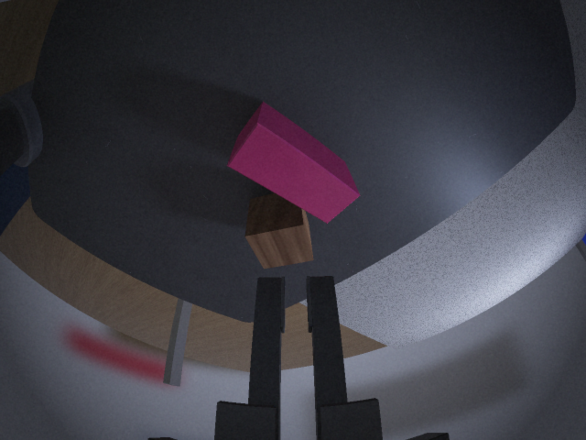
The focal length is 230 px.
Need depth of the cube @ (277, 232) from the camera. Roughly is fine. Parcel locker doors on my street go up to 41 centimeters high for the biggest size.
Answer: 17 centimeters
